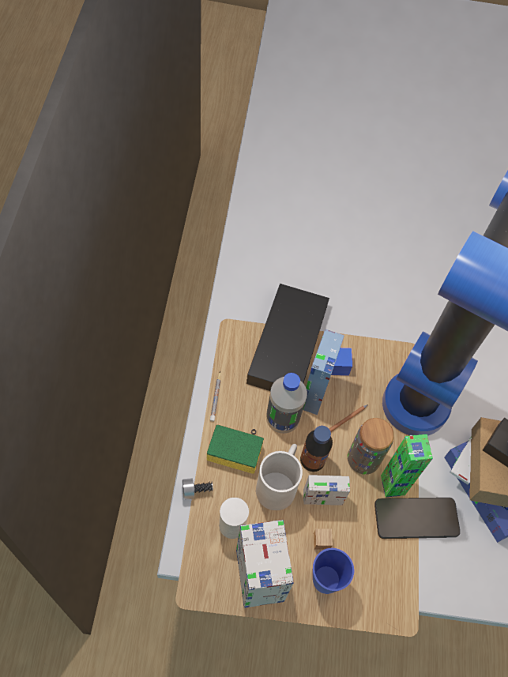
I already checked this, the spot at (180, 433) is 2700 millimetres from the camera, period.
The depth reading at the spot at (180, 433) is 2700 millimetres.
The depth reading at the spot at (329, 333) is 1580 millimetres.
